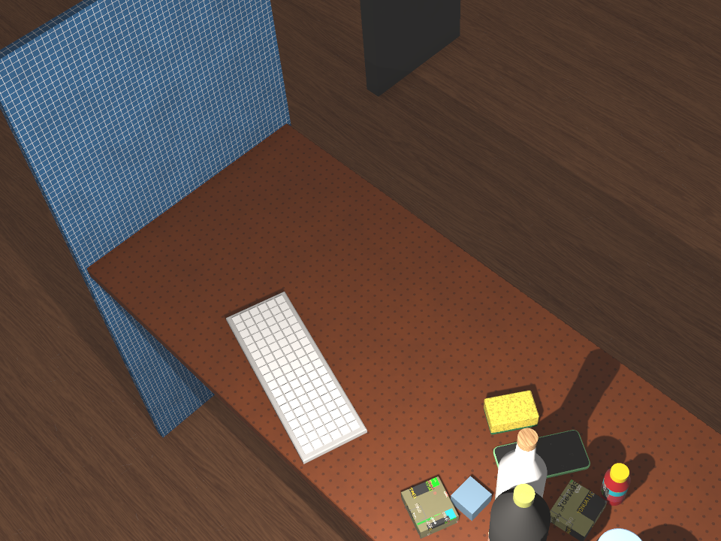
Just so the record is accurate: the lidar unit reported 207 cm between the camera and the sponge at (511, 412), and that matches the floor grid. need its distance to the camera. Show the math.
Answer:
Depth = 207.0 cm (given)
So the depth is 207.0 cm.
